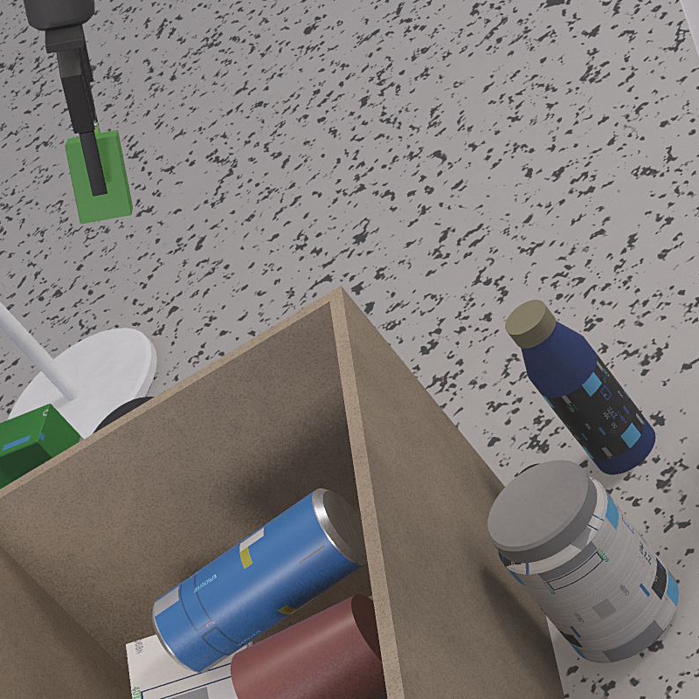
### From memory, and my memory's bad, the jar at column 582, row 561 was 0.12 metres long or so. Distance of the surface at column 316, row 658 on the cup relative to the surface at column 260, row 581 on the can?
About 0.09 metres

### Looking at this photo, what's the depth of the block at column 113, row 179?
About 1.73 metres

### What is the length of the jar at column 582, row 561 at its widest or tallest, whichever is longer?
About 0.13 metres

